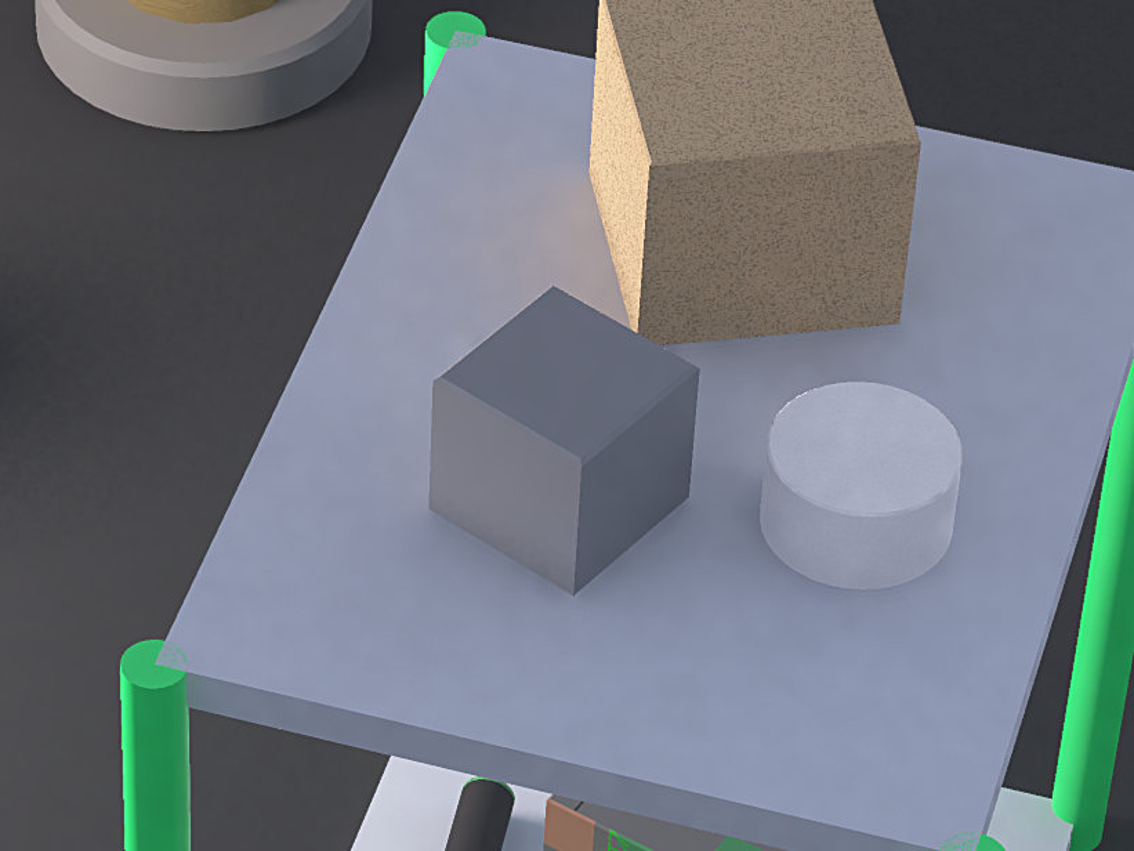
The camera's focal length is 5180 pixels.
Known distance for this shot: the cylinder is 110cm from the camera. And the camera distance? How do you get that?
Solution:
Distance from the camera ≈ 110.0 cm (from the question)
There's nothing to calculate: the depth is 110.0 cm.
